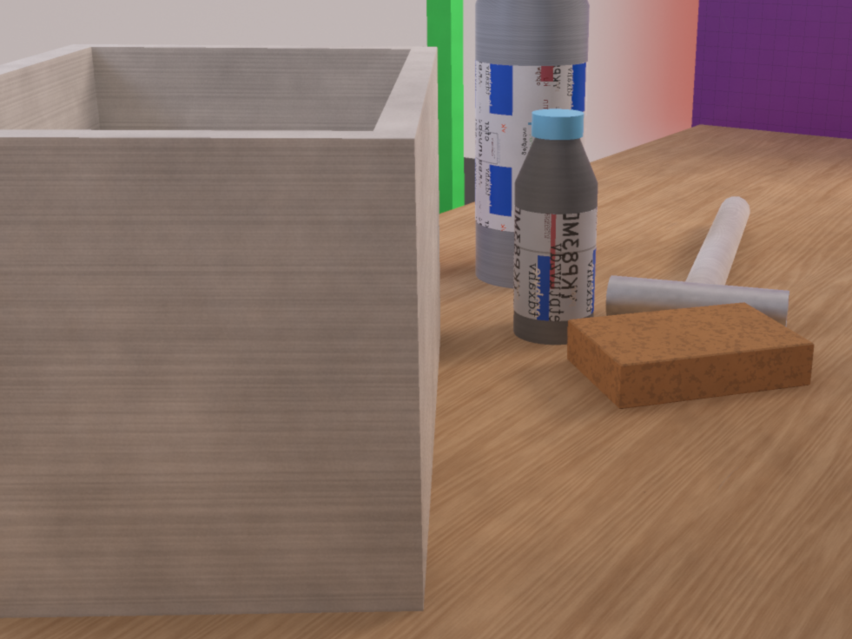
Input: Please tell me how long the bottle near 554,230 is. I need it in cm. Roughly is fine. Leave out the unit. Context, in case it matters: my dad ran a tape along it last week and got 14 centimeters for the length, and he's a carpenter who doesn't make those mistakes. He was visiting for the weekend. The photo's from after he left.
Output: 14
